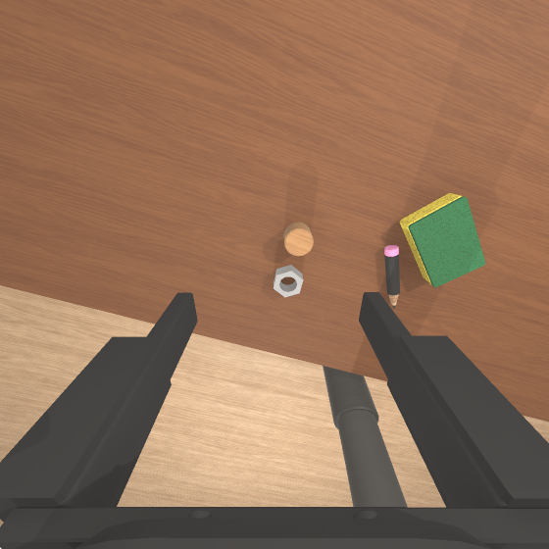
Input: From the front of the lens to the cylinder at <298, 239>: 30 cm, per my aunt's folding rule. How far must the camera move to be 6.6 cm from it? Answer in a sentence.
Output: That would be 23.4 cm.
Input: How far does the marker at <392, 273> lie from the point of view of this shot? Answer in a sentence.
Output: The depth of the marker at <392, 273> is 33.6 cm.
